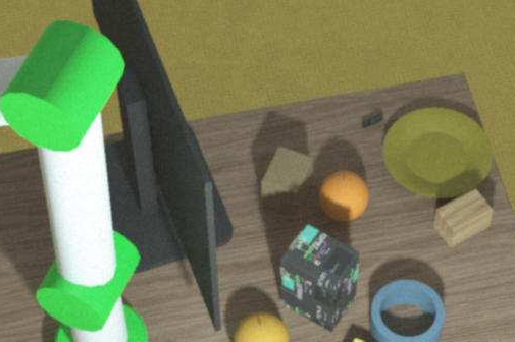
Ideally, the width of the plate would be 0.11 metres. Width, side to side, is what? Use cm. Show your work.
Depth: about 227.1 cm
Edge pixels: (383, 153), (492, 153)
Span in the image = 492 - 383 = 109 px
Focal length: about 1550 px
Real span = depth * span in the image / focal length = 227.1 * 109 / 1550 = 16.0 cm
